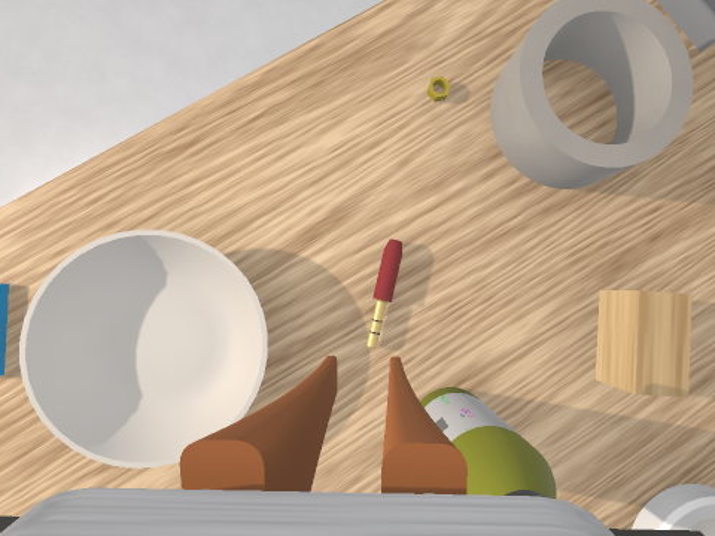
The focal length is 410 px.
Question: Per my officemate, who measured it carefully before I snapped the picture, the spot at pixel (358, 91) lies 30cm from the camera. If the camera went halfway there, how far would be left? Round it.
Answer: 15cm.

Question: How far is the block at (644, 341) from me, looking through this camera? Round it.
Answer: 25cm.

